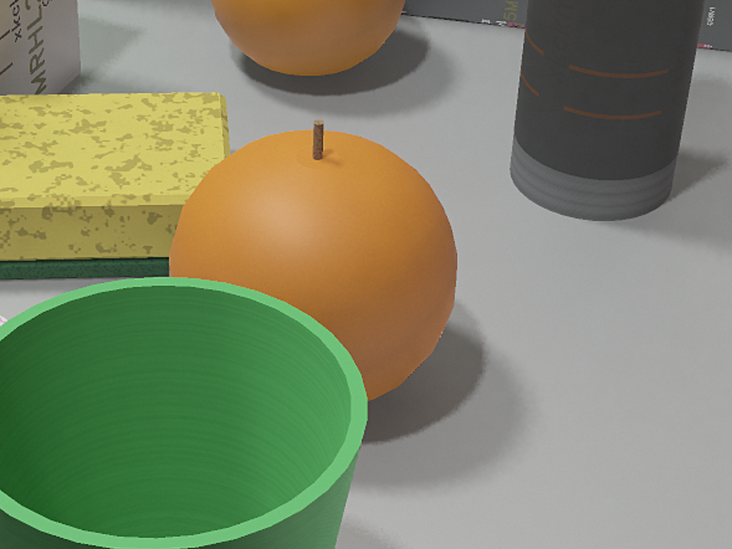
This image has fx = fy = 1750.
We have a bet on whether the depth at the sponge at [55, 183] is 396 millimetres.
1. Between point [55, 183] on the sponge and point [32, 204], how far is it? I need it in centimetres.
1
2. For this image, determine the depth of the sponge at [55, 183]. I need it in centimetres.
49.1
